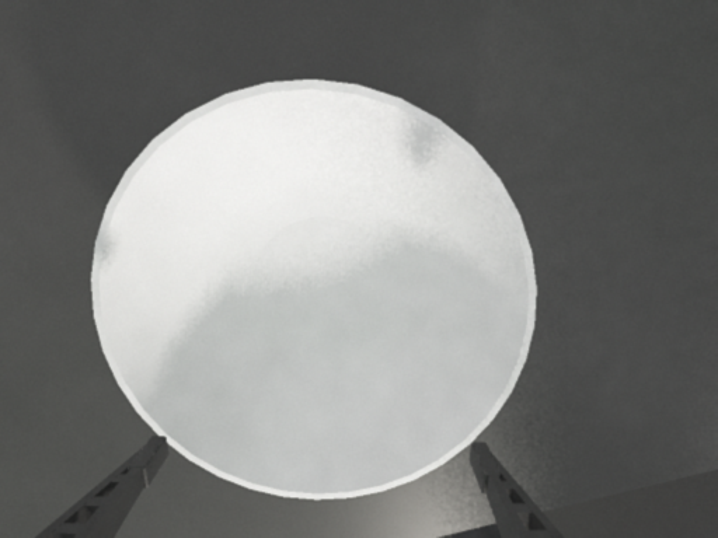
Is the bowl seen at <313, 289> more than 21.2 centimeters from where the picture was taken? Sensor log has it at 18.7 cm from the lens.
no
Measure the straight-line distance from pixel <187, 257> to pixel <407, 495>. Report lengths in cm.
19 centimeters
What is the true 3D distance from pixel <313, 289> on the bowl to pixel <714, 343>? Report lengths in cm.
22 centimeters
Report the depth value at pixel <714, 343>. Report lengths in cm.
19.9 centimeters
